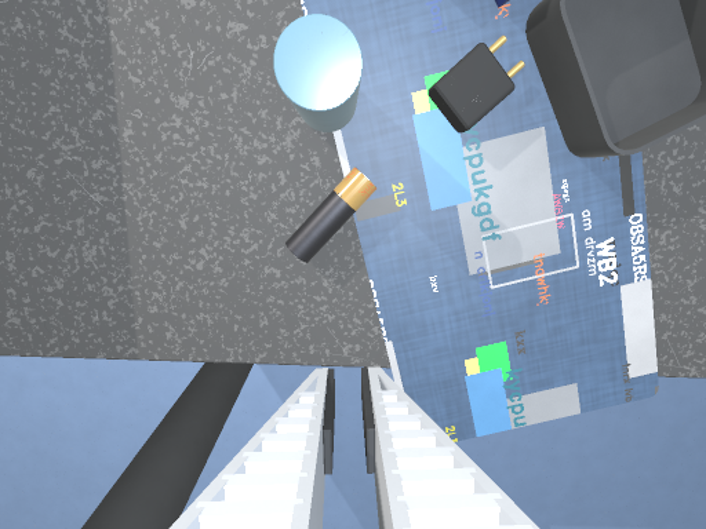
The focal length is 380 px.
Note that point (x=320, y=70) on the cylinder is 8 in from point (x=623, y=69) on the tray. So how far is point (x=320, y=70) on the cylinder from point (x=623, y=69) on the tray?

8 in.

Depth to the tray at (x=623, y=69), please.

9 in.

